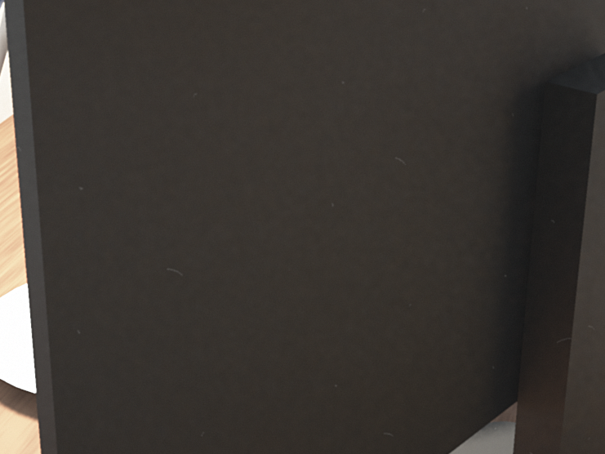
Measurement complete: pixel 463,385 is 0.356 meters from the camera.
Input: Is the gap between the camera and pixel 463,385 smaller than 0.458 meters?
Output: Yes.
